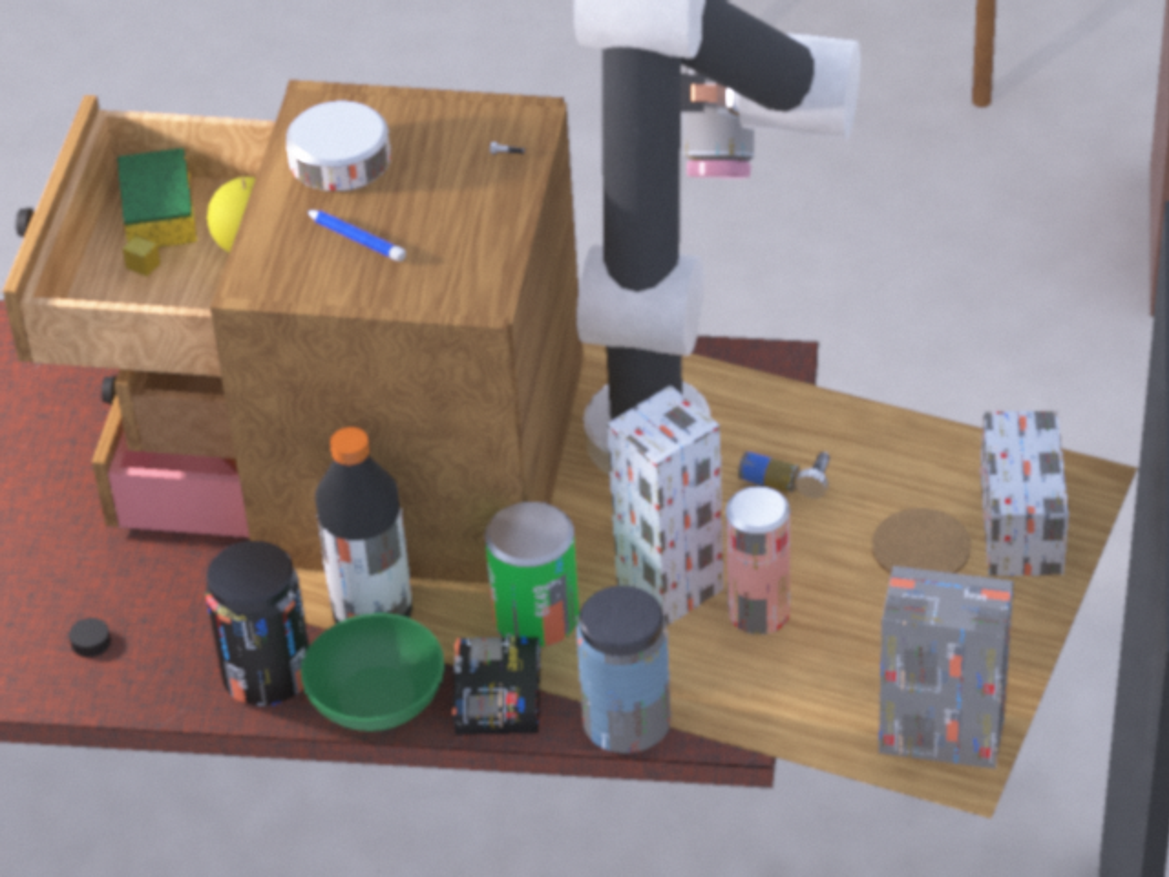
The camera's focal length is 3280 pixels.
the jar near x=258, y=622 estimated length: 0.5 ft.
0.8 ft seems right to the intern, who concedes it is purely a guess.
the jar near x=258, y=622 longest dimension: 0.5 ft.
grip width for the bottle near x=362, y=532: 0.2 ft.
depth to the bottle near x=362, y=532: 8.9 ft.
